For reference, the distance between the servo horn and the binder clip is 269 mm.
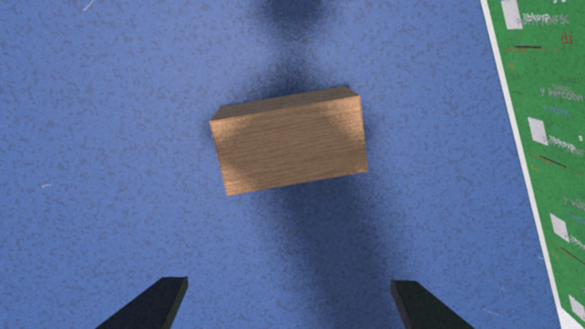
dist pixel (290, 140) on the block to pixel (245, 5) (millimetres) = 107
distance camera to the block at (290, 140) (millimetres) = 249
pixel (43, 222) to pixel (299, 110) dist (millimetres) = 238
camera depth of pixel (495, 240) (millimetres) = 348
